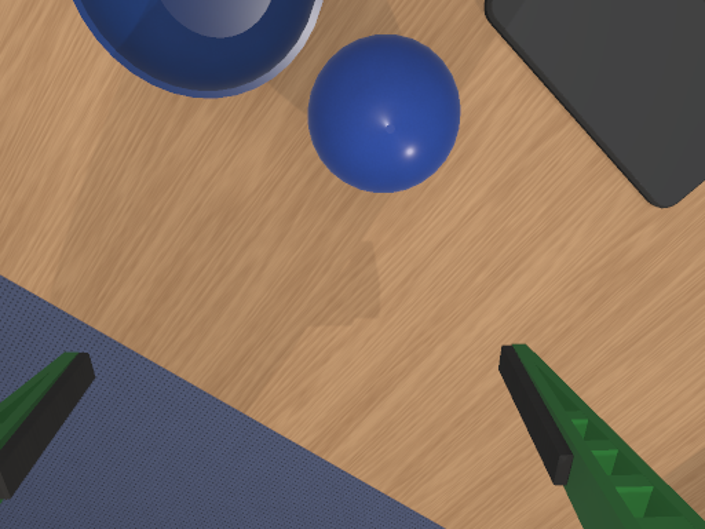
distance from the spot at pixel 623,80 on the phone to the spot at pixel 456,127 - 0.098m
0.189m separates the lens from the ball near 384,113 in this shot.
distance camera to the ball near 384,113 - 0.189m
